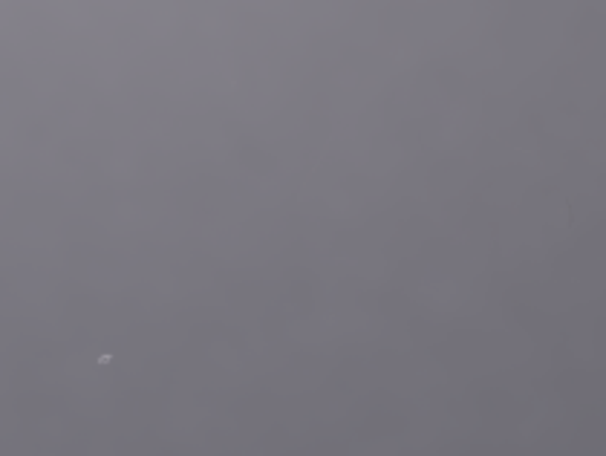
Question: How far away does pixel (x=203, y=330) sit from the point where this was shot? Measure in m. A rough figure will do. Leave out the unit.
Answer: 0.35

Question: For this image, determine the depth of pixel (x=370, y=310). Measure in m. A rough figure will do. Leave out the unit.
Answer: 0.35

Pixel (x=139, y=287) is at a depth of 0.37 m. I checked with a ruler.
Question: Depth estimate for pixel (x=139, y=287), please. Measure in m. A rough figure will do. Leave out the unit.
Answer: 0.37

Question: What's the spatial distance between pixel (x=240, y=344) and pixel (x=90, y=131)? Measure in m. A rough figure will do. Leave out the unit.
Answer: 0.07

